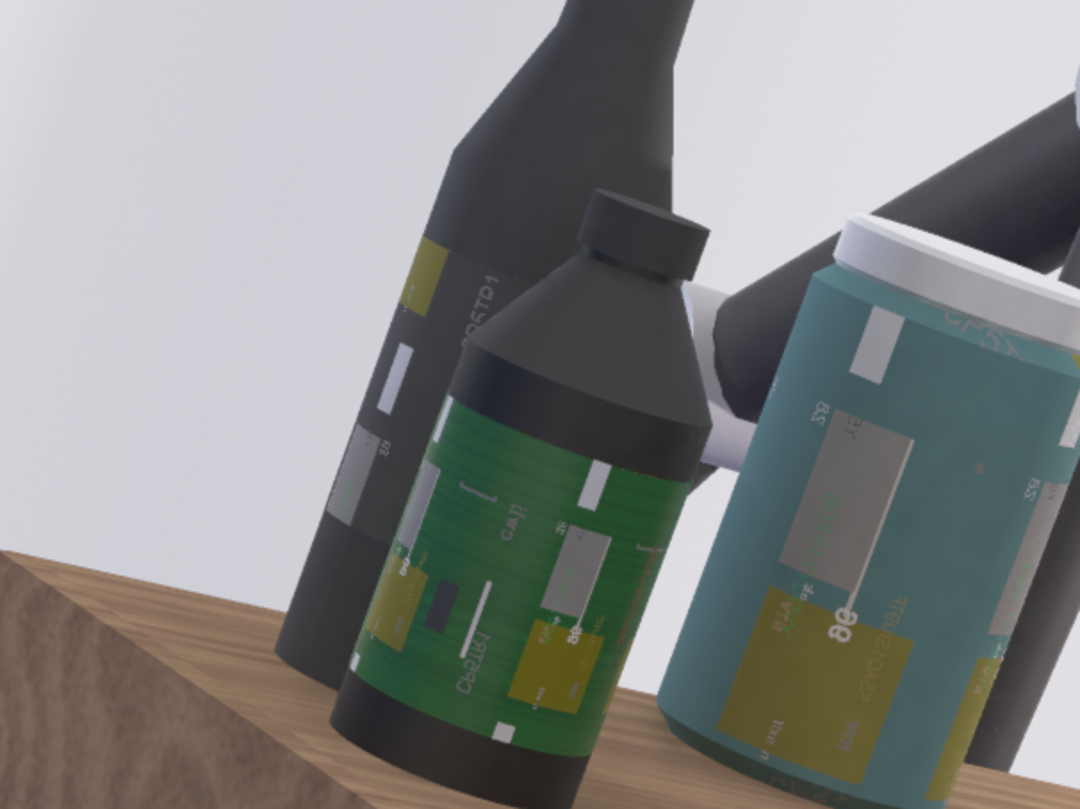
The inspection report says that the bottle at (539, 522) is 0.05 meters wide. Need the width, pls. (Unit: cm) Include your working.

Real span ~ 5.0 cm, as given
There's nothing to calculate: the width is 5.0 cm.
